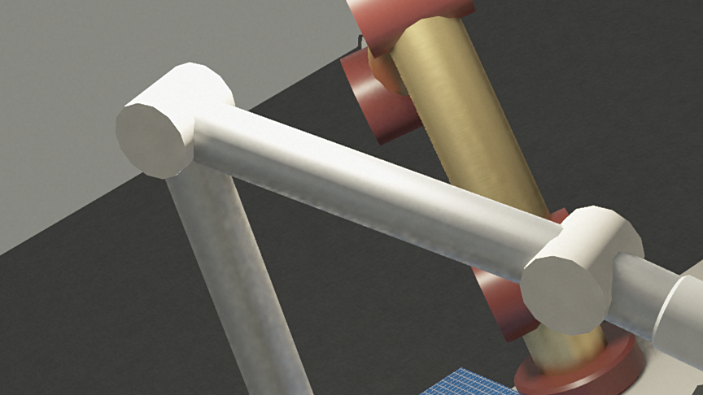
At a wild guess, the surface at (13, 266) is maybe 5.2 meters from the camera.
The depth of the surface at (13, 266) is 5.82 meters.
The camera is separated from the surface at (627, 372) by 1.84 meters.
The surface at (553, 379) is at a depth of 1.86 meters.
